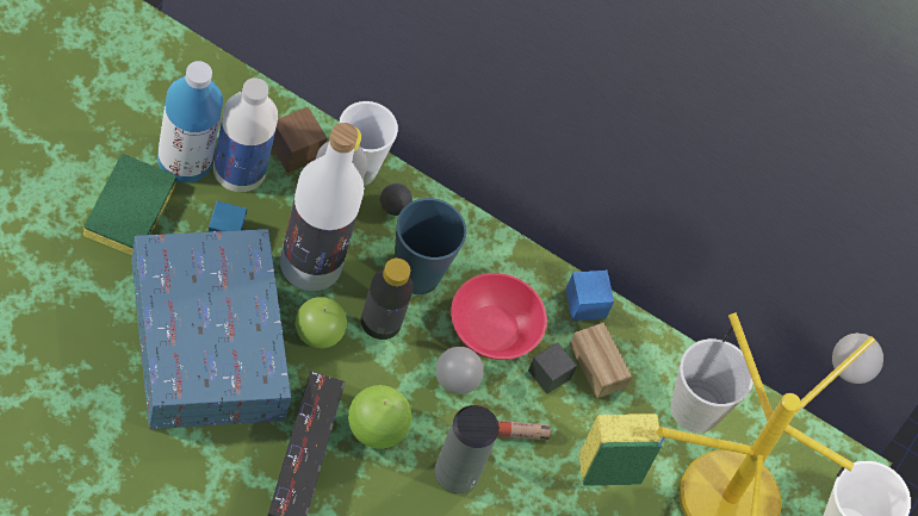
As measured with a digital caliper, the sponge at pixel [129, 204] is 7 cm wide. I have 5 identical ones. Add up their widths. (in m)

That comes to 0.35 metres.

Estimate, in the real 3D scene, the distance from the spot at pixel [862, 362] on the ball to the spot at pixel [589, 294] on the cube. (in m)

0.34 metres

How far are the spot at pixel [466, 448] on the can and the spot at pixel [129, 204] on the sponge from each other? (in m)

0.48 metres

